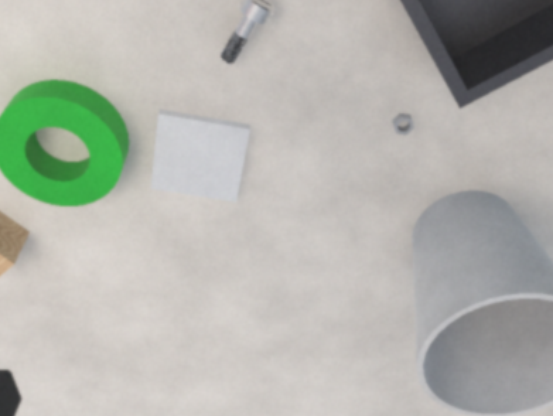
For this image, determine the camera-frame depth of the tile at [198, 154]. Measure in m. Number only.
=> 0.352
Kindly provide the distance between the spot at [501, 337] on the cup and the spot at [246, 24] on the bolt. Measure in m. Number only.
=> 0.214
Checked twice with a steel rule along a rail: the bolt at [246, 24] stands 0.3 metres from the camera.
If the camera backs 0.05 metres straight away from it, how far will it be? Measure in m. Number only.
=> 0.35
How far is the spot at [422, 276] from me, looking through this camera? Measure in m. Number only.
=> 0.337
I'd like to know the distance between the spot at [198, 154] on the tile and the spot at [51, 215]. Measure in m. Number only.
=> 0.097
